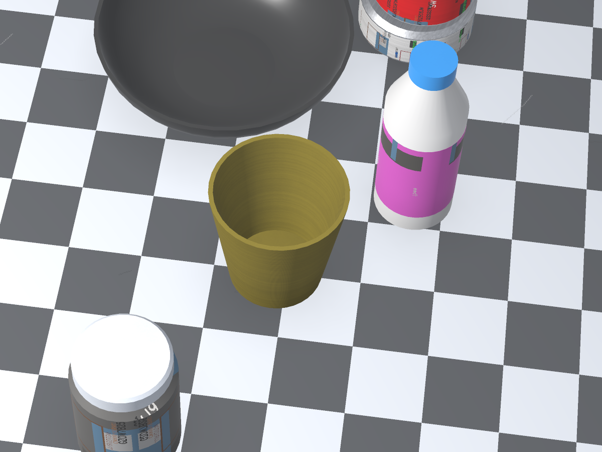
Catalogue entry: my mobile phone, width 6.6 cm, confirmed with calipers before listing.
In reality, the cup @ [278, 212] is 8.5 cm wide.
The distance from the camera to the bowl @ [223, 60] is 128.7 cm.
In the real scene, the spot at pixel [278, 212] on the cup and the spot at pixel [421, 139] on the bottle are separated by 12.1 cm, point to point.
